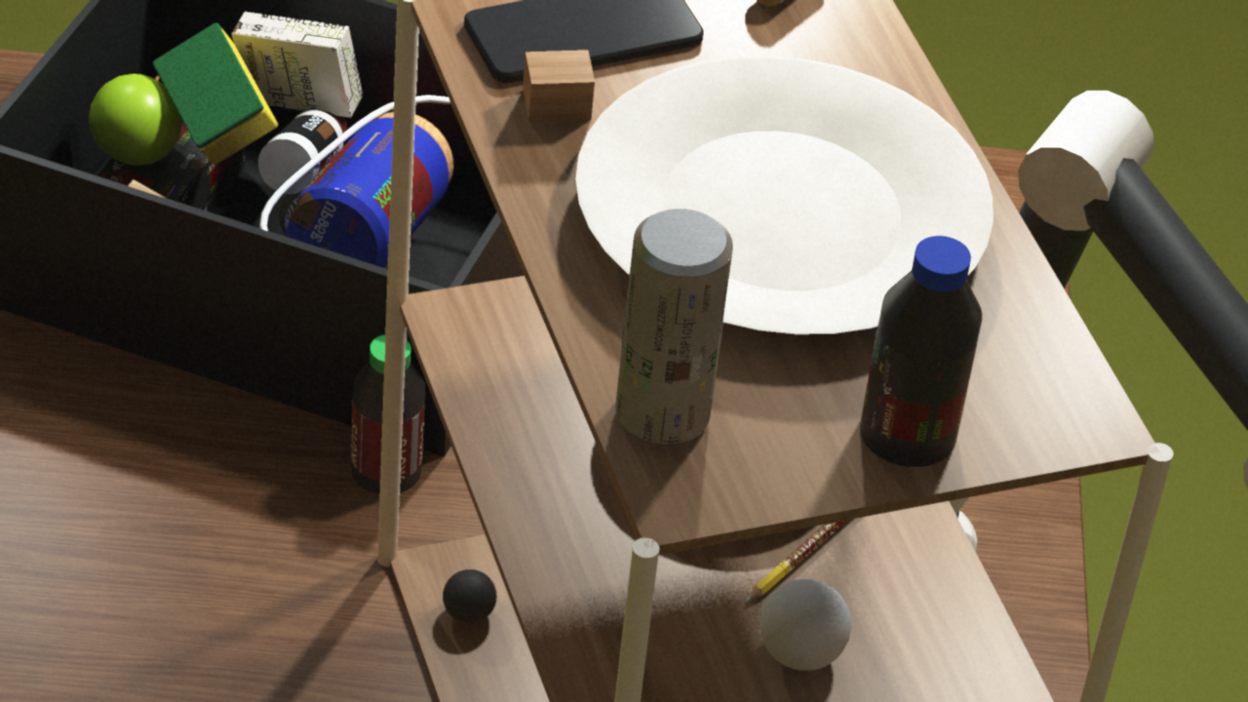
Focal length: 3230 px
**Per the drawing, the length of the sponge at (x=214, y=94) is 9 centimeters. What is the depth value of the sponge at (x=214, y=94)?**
The depth is 228 centimeters.

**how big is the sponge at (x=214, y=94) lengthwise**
From what you told me, 9 centimeters.

